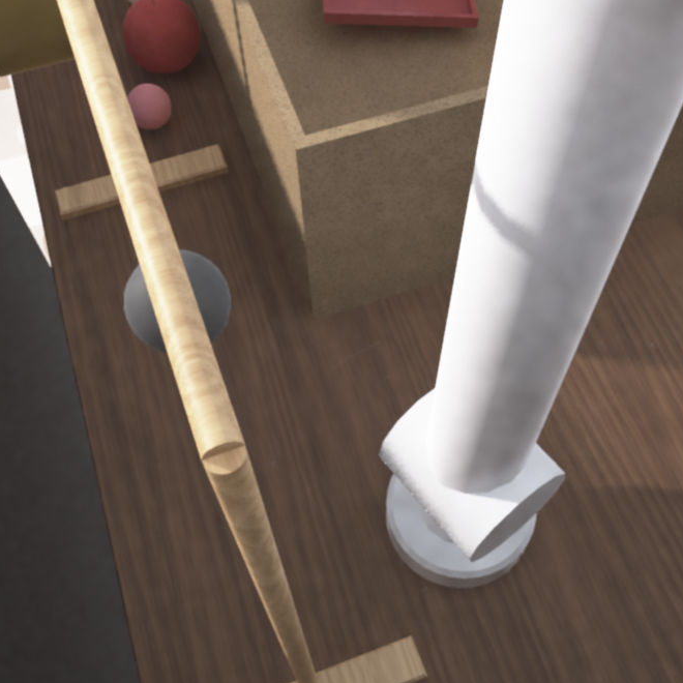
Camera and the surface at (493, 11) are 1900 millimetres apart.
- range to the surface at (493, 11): 1900 millimetres
